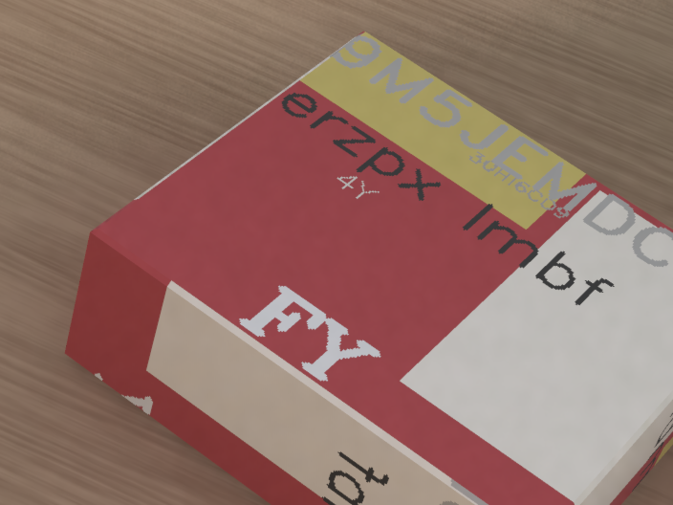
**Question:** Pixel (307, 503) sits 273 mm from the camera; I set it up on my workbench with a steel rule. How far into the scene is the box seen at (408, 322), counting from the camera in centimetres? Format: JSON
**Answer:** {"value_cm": 27.2}

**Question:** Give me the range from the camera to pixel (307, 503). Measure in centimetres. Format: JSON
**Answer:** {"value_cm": 27.3}

